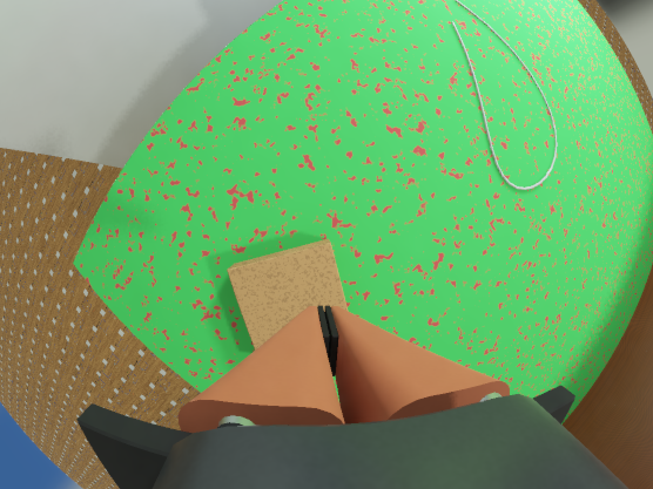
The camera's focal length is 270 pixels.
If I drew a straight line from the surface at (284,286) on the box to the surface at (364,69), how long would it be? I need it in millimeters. 215
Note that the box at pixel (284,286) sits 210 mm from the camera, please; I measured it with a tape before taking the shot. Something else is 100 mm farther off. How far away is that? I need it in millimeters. 310
